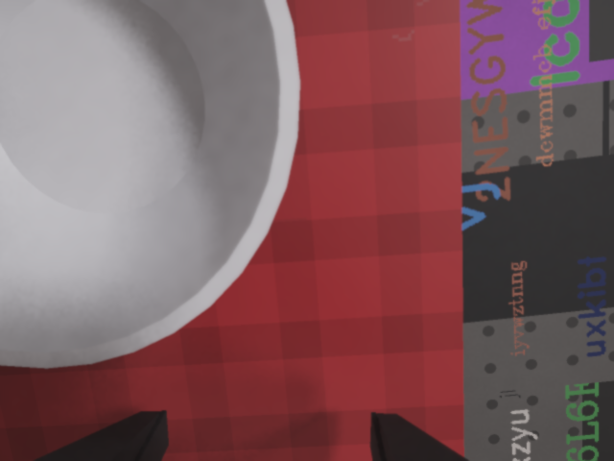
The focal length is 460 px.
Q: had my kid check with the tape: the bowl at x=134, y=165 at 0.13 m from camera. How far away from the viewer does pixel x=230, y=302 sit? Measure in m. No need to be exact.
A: Approximately 0.14 m.
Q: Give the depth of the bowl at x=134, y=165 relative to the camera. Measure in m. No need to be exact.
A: 0.13 m.
